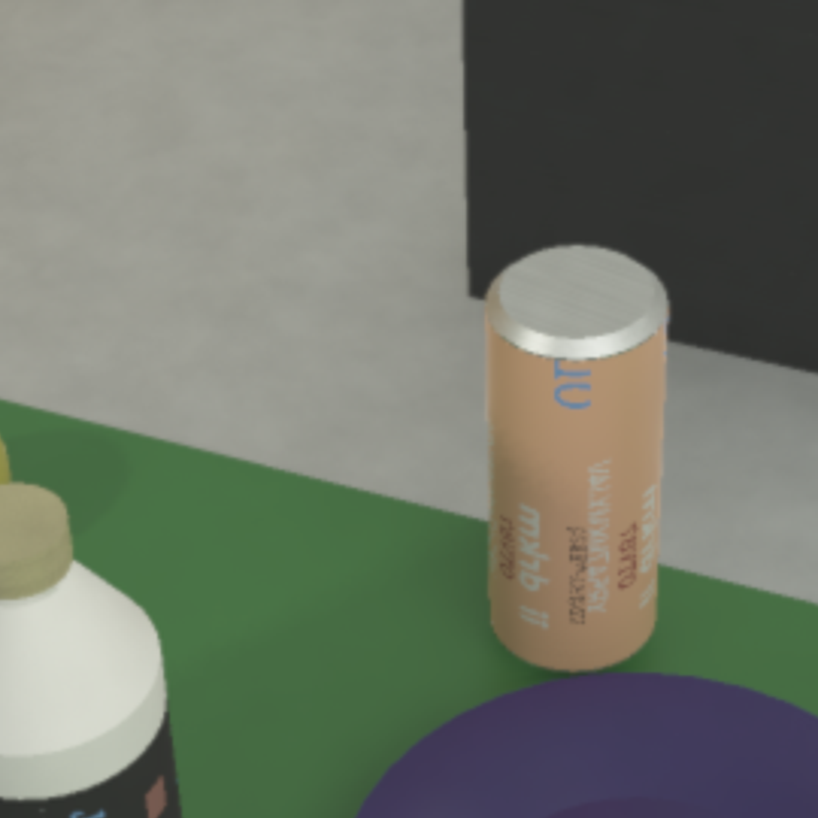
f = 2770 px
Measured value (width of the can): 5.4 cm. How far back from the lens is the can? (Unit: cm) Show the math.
Actual size ≈ 5.4 cm (given)
Endpoints: (489, 458), (661, 458)
Apparent size = 661 - 489 = 172 px
Distance = focal length × actual size / apparent size = 2770 × 5.4 / 172 = 87.0 cm
